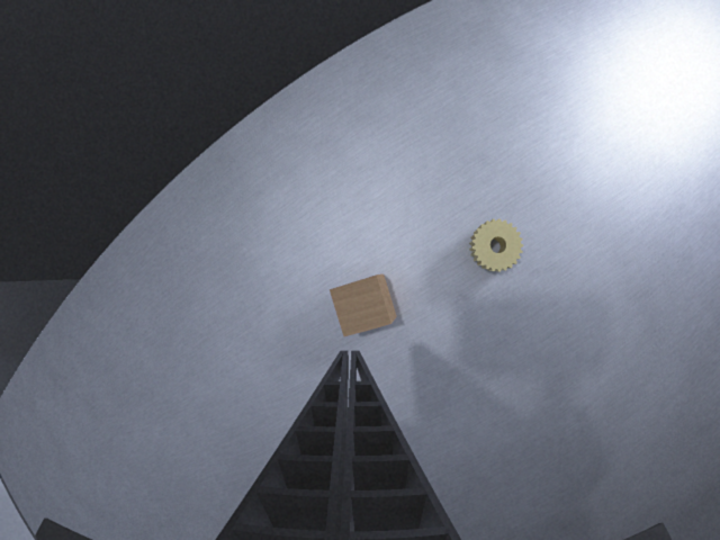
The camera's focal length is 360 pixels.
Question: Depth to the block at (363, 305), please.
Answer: I'd say 17.8 cm.

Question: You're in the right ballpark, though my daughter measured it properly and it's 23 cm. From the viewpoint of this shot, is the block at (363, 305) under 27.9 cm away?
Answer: yes

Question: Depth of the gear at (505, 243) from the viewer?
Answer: Depth: 22.1 cm.

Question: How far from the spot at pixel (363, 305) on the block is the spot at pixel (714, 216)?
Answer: 31.7 cm

